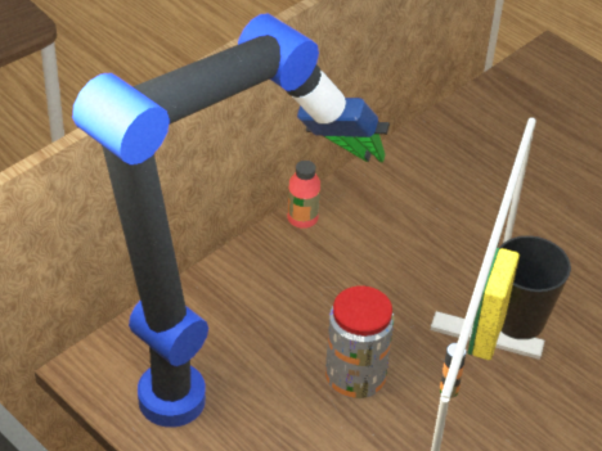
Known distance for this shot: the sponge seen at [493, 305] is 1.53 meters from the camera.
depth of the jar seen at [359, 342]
around 1.8 meters

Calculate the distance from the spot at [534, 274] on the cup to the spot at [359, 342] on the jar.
around 0.25 meters

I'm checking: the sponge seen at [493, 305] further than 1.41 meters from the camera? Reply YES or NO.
YES

